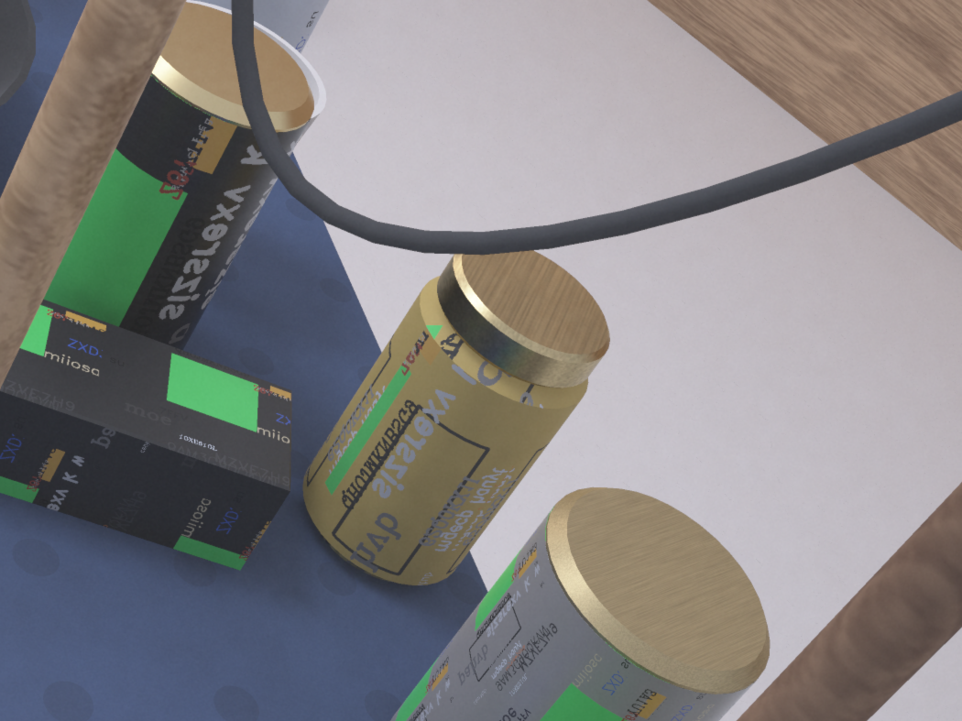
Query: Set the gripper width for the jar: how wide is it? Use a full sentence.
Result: Width-wise, the jar comes in at 6.2 cm.
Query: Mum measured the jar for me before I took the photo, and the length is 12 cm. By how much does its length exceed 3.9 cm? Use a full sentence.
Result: Going by the figure you gave, it's 8.1 cm.
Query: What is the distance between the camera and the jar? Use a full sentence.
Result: Seen from the camera, the jar lies at a depth of 51.7 cm.
